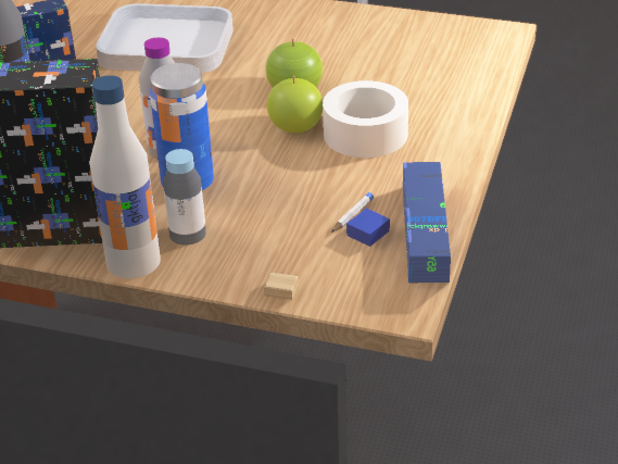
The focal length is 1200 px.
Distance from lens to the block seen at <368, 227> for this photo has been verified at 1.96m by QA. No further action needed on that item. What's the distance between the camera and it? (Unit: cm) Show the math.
Distance from the camera ≈ 196.0 cm (from the question)
There's nothing to calculate: the depth is 196.0 cm.
